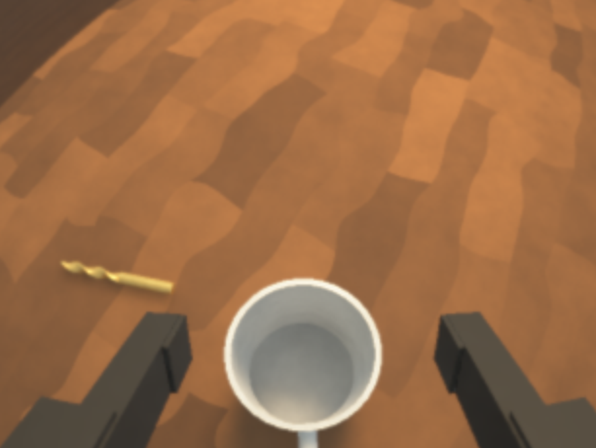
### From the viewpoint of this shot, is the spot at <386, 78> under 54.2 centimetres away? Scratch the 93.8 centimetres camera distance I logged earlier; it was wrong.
yes

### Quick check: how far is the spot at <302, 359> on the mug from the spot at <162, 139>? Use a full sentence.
Measured in 3D, the distance from the spot at <302, 359> on the mug to the spot at <162, 139> is 25.5 centimetres.

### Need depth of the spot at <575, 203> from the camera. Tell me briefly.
The scene depth at the spot at <575, 203> is 36.8 centimetres.

